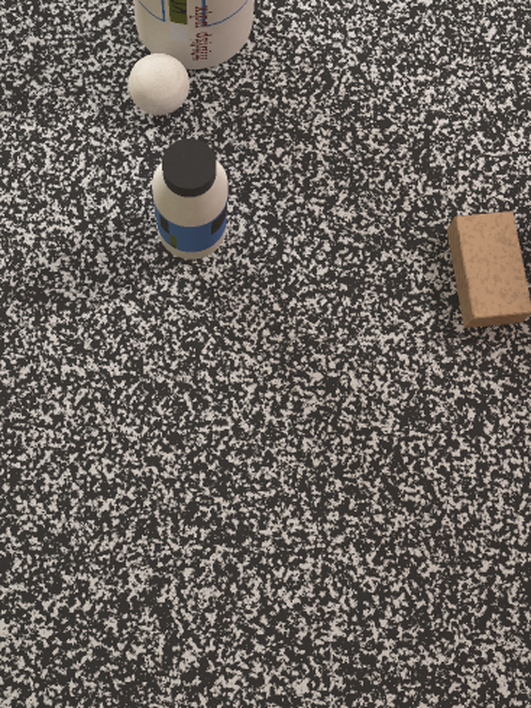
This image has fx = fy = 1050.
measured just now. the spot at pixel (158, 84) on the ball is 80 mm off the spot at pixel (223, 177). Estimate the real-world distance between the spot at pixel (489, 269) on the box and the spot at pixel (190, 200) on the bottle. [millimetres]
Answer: roughly 158 mm
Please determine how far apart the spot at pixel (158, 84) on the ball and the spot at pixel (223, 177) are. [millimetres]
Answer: 80 mm
